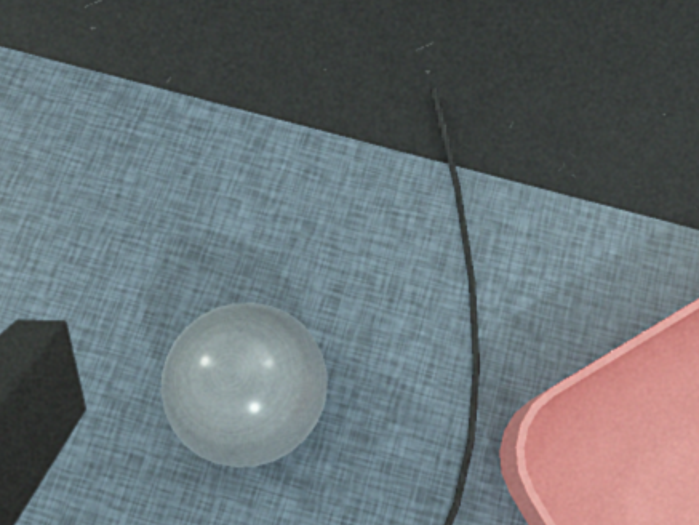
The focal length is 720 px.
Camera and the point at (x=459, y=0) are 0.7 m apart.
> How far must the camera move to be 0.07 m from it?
0.63 m
